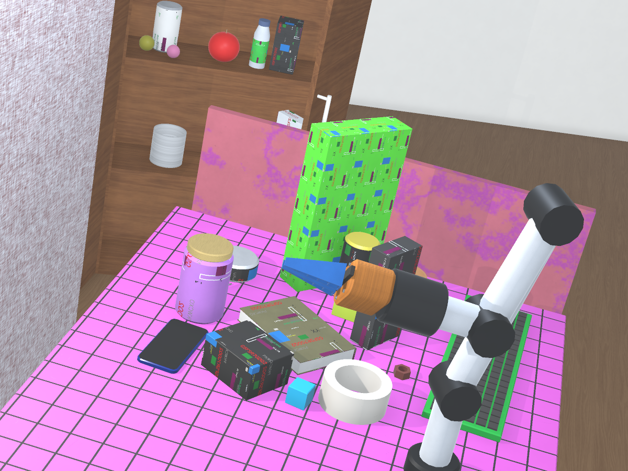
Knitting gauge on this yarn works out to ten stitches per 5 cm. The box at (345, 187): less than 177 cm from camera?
no
